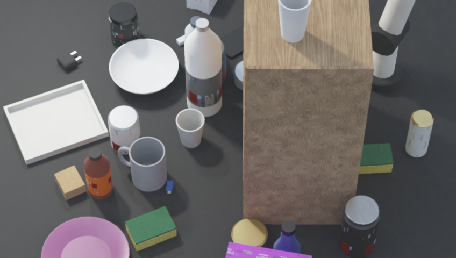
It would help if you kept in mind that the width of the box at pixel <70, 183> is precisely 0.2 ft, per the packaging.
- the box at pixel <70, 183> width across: 0.2 ft
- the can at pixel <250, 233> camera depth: 10.4 ft
